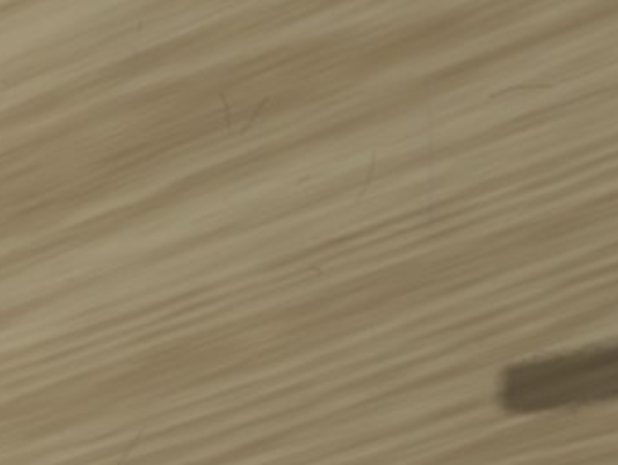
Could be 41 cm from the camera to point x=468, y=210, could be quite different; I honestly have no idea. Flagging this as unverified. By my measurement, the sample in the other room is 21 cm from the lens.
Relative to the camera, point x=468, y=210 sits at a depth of 14 cm.
